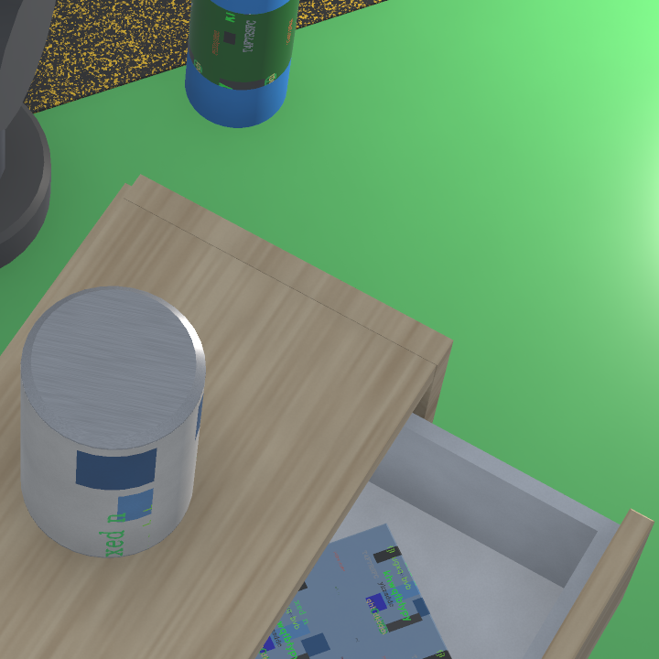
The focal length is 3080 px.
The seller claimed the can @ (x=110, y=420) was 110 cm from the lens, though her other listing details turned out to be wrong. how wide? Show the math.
Distance from the camera ~ 123.4 cm
Edge pixels: (20, 421), (199, 421)
Span in the image = 199 - 20 = 179 px
Real span = distance from the camera * span in the image / focal length = 123.4 * 179 / 3080 = 7.2 cm
